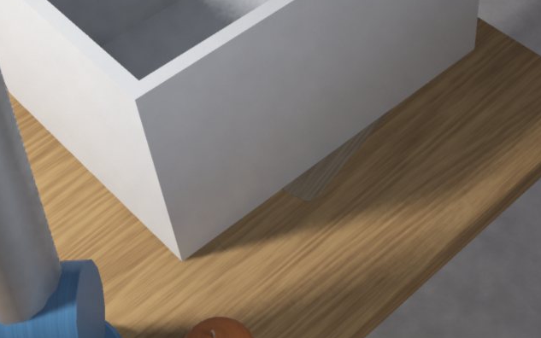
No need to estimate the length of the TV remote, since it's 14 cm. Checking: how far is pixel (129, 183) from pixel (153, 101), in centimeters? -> 16 cm
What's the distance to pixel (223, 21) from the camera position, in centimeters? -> 113 cm
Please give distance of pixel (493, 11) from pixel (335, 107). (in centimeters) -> 123 cm
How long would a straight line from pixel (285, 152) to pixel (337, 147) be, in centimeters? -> 8 cm
